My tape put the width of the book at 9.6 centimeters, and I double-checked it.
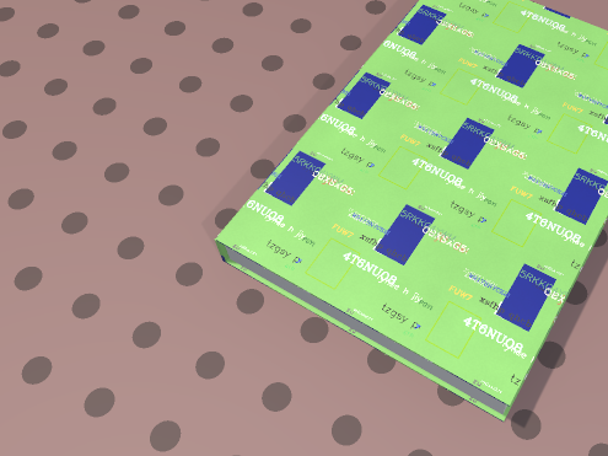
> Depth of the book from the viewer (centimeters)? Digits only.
23.3
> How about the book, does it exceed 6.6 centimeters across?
yes
